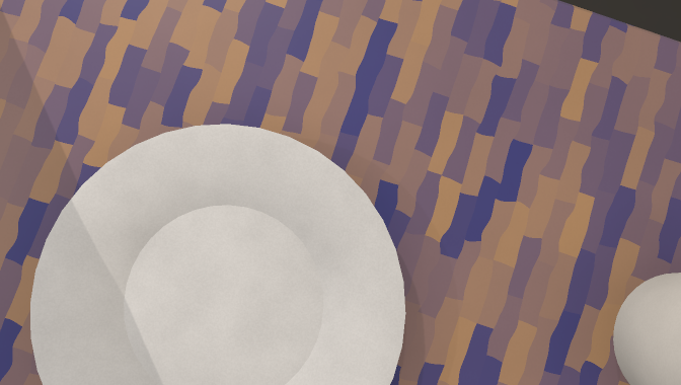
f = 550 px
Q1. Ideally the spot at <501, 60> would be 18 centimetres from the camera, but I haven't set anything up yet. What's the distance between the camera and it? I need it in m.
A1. 0.237 m.

